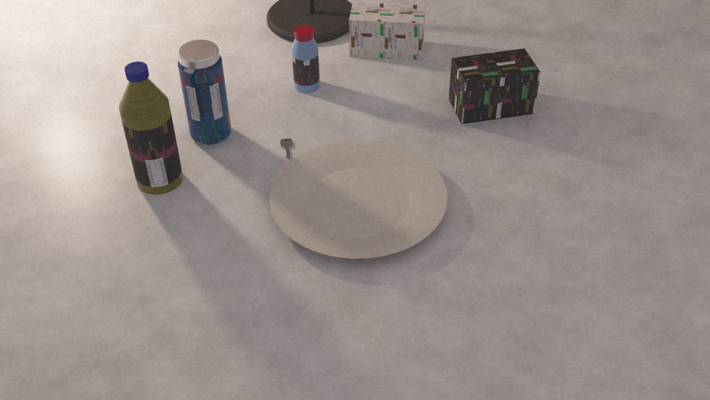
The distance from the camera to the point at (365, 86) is 1449 millimeters.
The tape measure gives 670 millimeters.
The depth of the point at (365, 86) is 670 millimeters.
